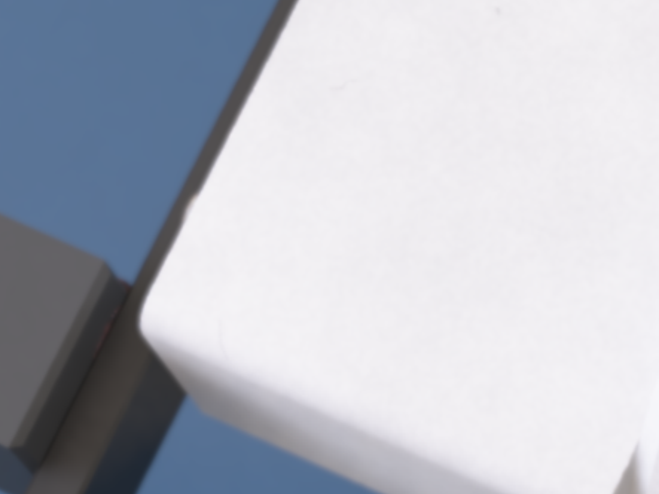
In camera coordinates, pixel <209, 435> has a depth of 818 mm.
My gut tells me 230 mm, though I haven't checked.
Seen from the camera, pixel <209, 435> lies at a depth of 818 mm.
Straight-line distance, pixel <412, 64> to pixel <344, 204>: 17 mm.
